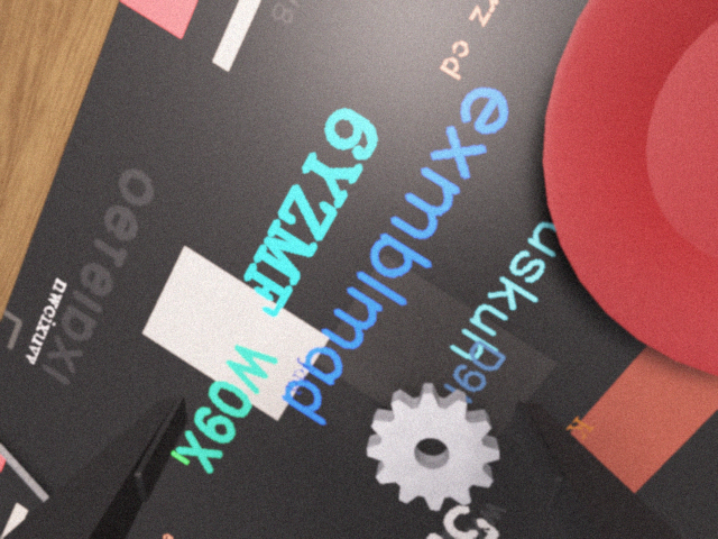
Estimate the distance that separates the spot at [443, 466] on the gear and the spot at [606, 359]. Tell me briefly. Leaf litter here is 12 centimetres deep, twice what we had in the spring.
Roughly 6.8 centimetres.
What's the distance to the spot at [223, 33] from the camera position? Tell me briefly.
Depth: 15 centimetres.
